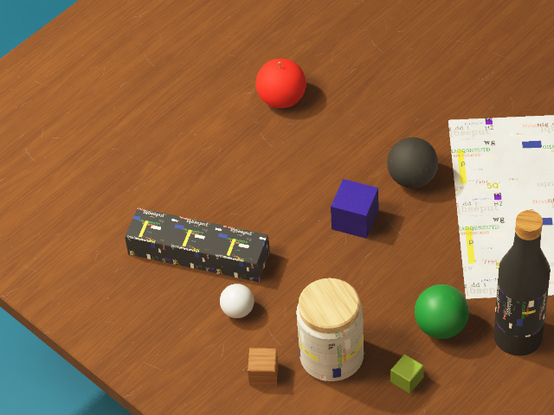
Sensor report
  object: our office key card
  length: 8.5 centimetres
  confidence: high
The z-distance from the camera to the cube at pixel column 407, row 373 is 211 centimetres.
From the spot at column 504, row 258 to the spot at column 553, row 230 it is 23 centimetres.
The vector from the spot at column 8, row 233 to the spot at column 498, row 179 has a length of 65 centimetres.
